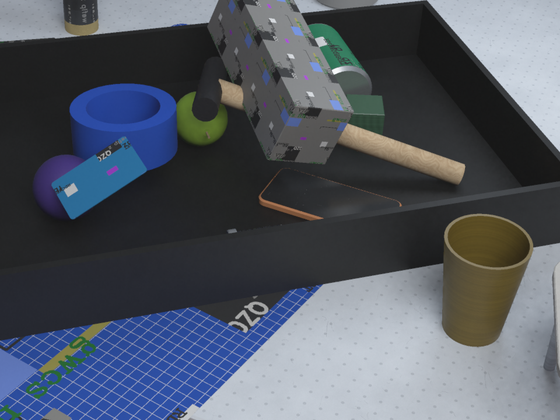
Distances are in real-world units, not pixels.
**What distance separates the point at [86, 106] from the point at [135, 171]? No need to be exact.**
12 centimeters

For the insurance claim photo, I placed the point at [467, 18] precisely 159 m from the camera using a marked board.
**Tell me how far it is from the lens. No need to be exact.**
That 159 m doesn't fit this picture. I'd estimate 159 centimeters.

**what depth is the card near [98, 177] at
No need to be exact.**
113 centimeters

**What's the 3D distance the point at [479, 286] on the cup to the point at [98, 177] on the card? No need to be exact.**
38 centimeters

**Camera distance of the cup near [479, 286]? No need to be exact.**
102 centimeters

